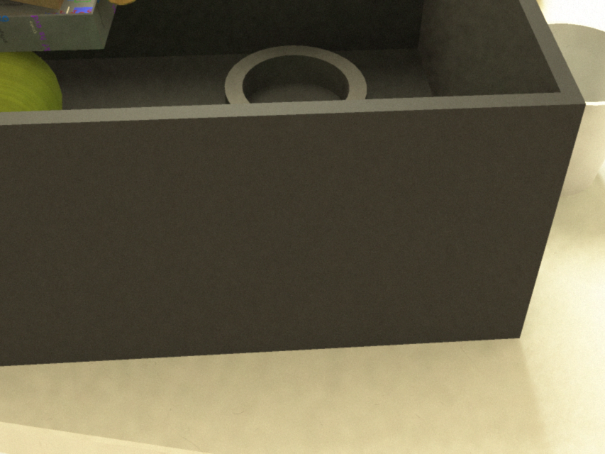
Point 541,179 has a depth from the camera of 19.2 inches.
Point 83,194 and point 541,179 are 8.8 inches apart.
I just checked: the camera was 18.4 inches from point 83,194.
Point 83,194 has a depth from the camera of 18.4 inches.
